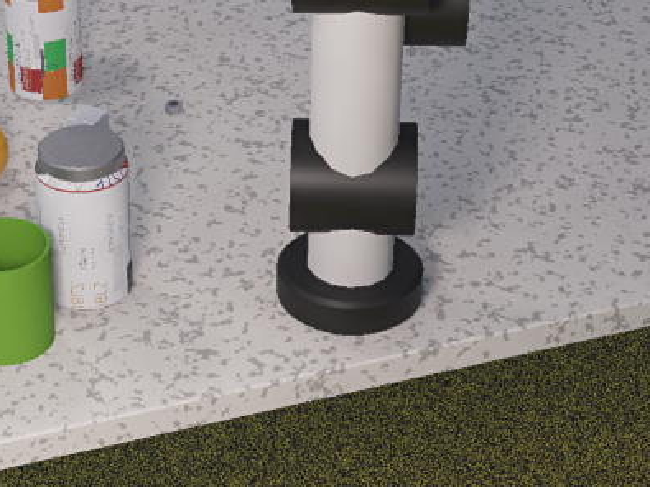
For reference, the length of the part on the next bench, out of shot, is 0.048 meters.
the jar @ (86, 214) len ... 0.16 meters
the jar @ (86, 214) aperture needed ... 0.08 meters
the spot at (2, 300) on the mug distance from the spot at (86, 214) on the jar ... 0.11 meters
